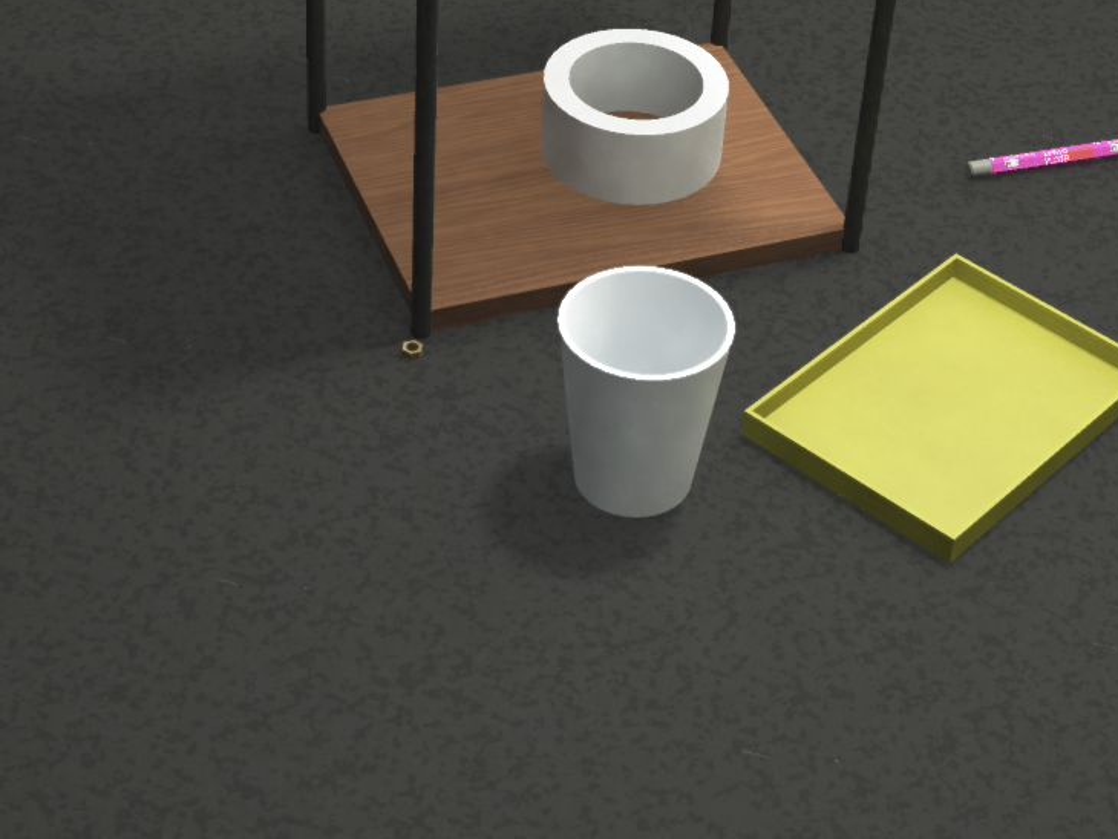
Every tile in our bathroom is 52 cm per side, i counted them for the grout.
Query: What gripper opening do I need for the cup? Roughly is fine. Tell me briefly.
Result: Maybe 7 cm.
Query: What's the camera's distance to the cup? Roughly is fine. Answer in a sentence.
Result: That's 128 cm.
